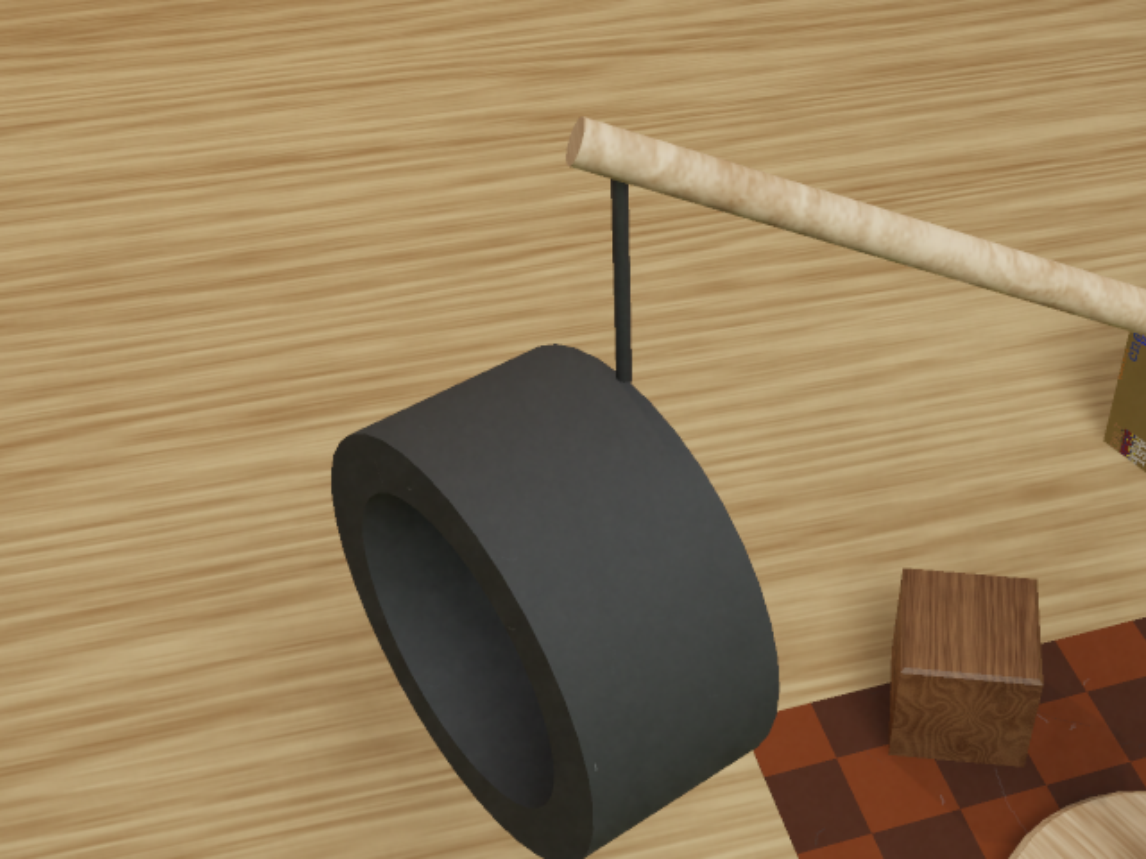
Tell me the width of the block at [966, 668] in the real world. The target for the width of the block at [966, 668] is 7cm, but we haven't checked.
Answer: 5cm
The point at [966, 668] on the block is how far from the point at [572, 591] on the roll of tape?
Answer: 28cm
